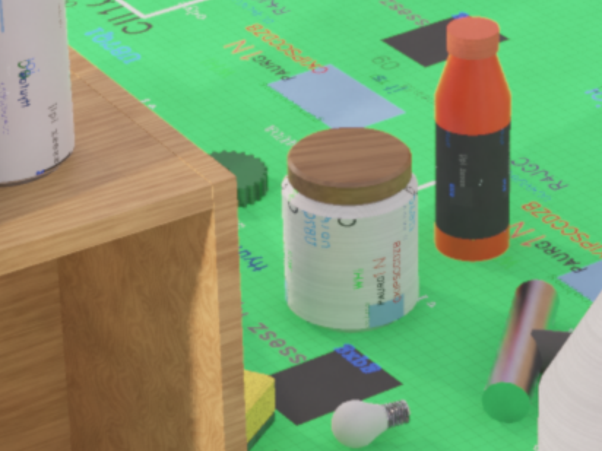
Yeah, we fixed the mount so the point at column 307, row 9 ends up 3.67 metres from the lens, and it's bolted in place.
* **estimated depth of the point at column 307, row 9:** 3.67 metres.
